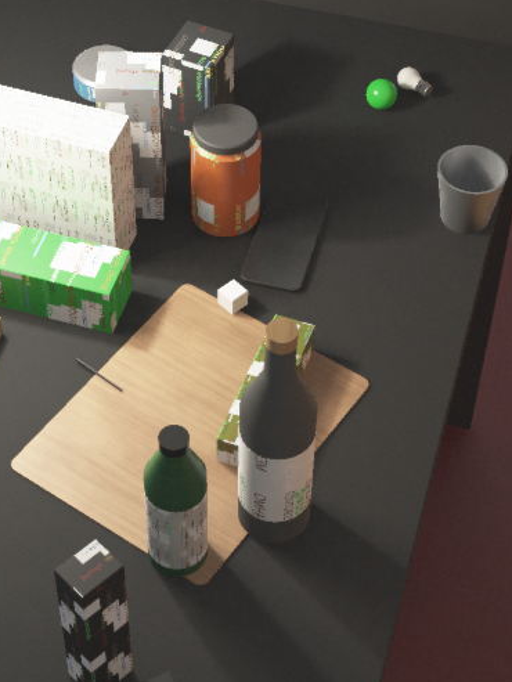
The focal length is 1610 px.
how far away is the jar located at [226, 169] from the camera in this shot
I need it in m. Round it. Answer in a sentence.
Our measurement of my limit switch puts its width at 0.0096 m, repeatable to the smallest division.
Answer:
The jar located at [226, 169] sits about 1.9 m away.
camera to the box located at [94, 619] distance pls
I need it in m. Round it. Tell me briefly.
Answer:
Estimated at 1.5 m.
